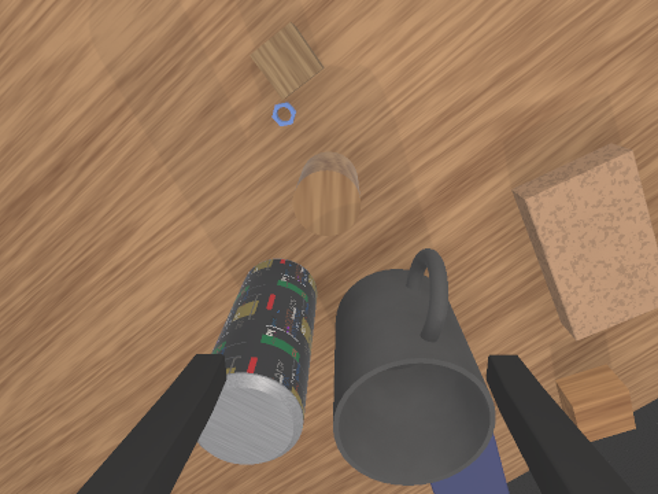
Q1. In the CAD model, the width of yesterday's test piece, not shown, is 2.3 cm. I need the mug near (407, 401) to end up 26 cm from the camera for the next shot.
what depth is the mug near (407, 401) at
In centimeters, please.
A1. 31.8

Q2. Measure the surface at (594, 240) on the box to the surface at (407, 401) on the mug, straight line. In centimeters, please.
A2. 16.6

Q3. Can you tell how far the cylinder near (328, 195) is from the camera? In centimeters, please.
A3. 24.9

